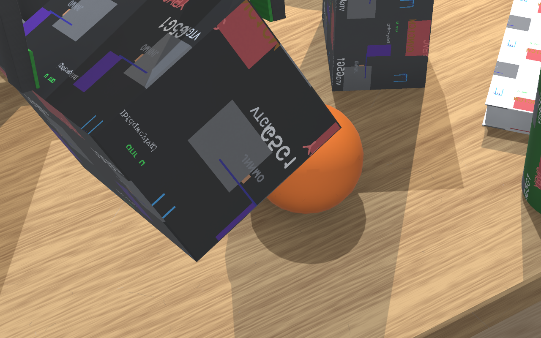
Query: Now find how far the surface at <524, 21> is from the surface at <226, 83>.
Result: About 62.6 cm, straight-line.
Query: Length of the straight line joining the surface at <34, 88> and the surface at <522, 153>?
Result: Just about 56.3 cm.
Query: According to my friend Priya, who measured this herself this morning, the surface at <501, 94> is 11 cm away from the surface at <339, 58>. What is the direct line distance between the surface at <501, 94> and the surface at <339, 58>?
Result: I'll go with the given 11 cm.
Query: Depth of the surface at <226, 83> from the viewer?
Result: That's 56.3 cm.
